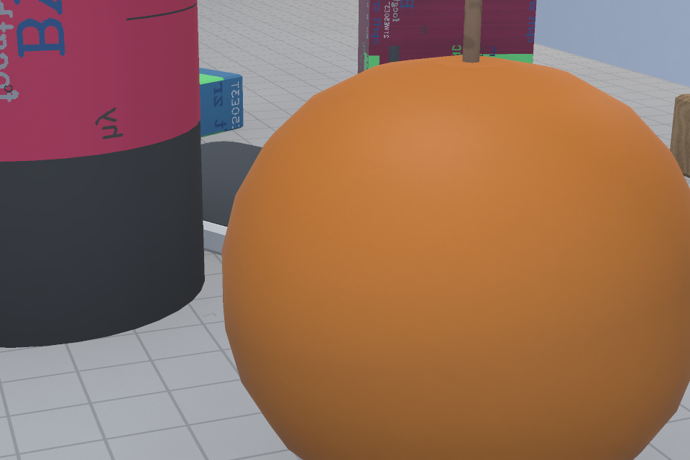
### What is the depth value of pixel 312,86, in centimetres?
Around 51.3 centimeters.

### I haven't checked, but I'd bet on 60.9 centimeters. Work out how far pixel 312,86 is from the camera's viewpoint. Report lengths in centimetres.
Looks like 51.3 centimeters.

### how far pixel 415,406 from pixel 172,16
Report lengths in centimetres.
Roughly 12.3 centimeters in a straight line.

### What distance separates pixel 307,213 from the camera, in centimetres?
Roughly 15.1 centimeters from the viewpoint.

